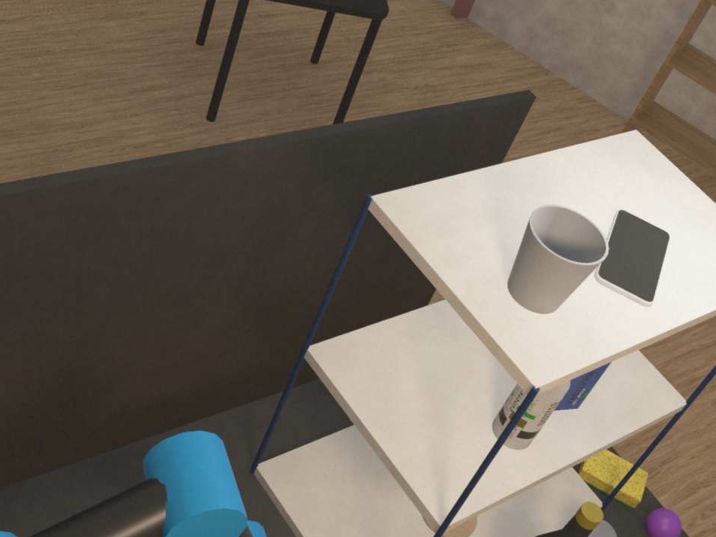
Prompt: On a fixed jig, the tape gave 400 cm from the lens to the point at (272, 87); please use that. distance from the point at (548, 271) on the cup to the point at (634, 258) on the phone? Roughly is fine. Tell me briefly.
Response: Straight line: 25 cm.

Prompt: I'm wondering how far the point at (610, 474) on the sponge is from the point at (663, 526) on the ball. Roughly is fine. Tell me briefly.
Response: It comes to 14 cm.

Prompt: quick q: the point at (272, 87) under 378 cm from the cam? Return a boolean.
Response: False

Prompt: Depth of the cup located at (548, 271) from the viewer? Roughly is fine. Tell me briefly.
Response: That's 135 cm.

